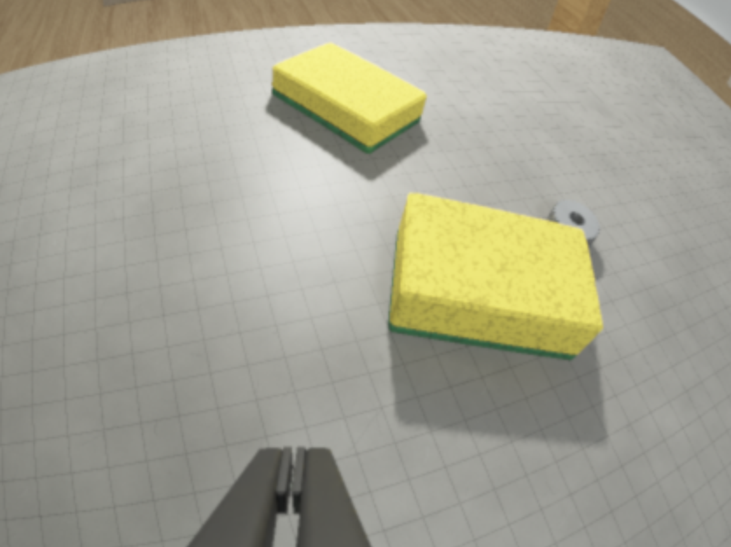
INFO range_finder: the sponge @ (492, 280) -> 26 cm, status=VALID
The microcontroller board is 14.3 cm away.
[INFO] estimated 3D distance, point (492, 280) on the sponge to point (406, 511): 12.7 cm
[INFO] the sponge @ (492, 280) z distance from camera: 26 cm
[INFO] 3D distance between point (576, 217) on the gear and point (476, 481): 20.8 cm
